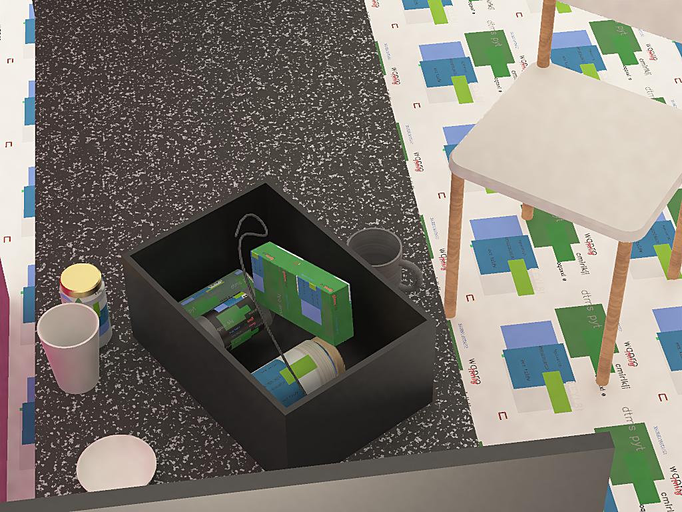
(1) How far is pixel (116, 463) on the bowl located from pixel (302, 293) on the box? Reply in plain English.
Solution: Straight line: 0.35 m.
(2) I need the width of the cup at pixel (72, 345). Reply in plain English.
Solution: 0.08 m
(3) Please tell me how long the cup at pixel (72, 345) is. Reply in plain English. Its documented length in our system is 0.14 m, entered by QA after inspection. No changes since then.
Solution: It's 0.14 m long.
